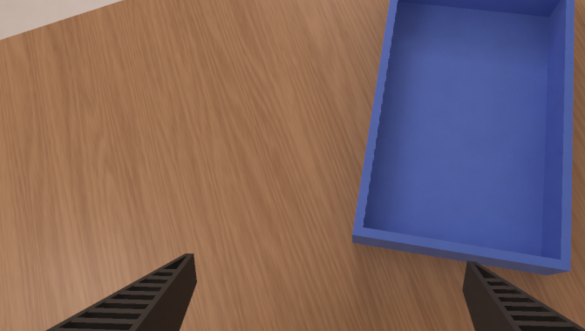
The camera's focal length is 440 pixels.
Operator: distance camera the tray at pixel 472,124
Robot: around 23 cm
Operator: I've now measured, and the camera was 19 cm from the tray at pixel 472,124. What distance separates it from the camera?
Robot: 19 cm
